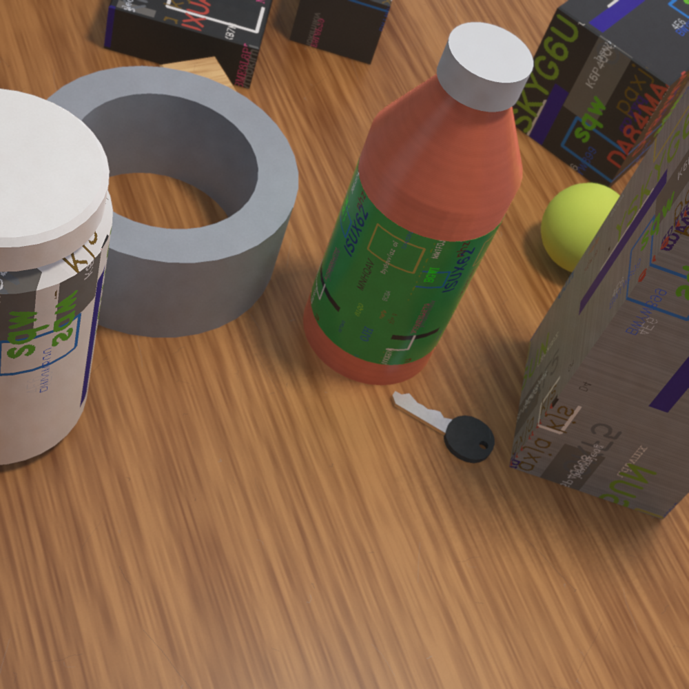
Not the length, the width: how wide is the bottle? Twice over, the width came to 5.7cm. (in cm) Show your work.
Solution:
Actual size ≈ 5.7 cm (from the question)
Answer: 5.7 cm
